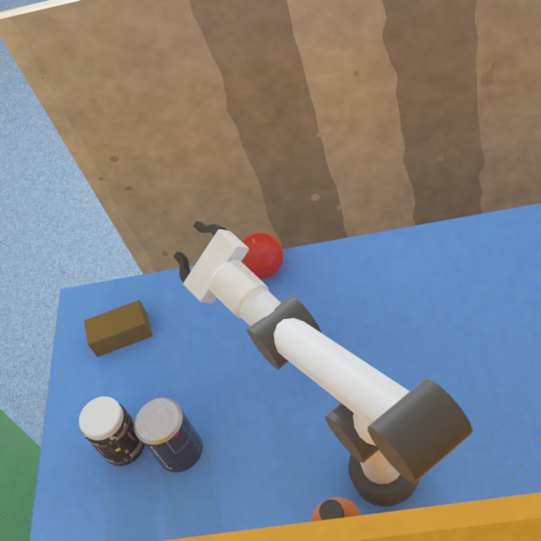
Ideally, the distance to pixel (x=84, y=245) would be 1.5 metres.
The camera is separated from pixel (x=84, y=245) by 2.57 metres.
